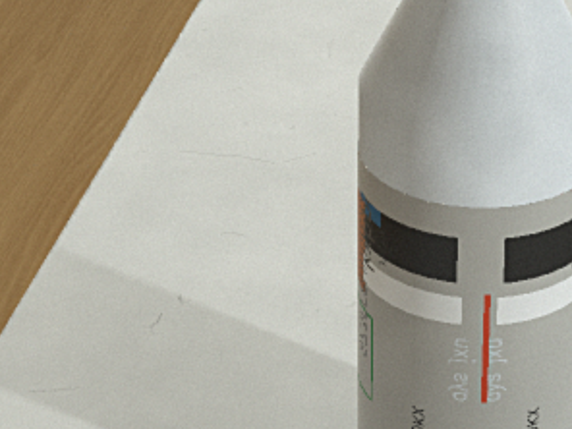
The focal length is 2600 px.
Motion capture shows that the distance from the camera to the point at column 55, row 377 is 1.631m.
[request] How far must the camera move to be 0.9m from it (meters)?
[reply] 0.731m.
